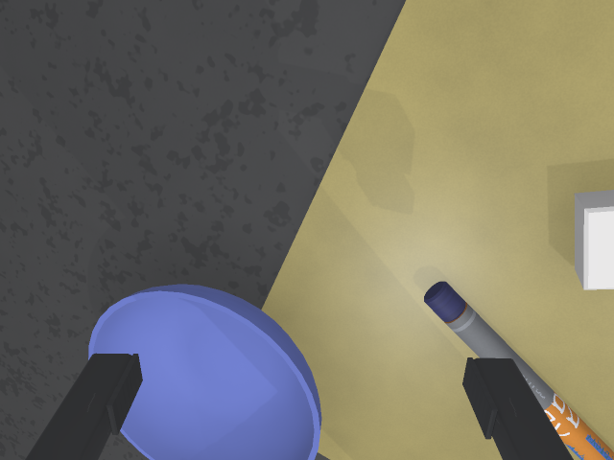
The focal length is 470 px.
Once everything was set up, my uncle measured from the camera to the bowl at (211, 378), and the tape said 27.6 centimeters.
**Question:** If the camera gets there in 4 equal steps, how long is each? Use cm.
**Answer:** It works out to 6.9 centimeters.

